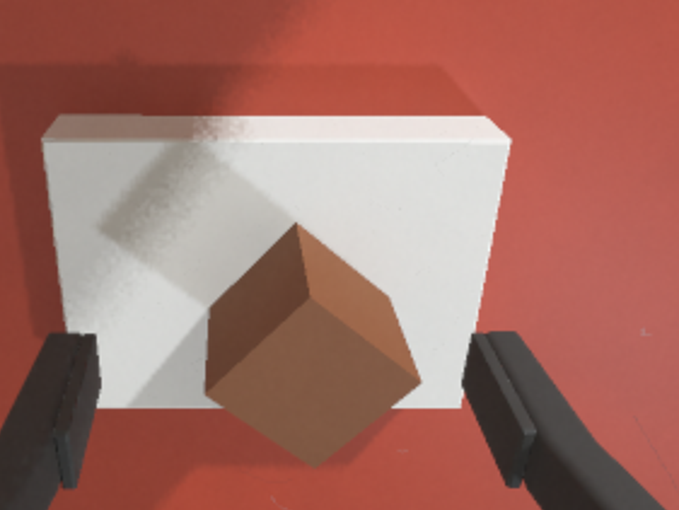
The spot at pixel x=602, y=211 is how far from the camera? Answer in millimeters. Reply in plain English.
Depth: 219 mm.
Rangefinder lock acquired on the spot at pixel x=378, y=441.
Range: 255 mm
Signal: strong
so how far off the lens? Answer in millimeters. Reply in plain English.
You said it's 255 mm.
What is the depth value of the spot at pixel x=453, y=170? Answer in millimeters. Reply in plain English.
Depth: 181 mm.
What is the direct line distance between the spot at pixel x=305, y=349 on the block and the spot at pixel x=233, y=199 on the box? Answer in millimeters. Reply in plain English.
46 mm
